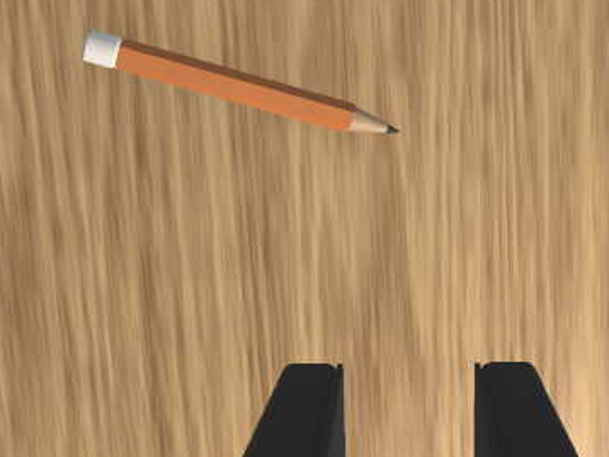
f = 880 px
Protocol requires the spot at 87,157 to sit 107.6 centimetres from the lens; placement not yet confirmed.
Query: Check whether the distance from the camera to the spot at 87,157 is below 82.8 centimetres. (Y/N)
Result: Y
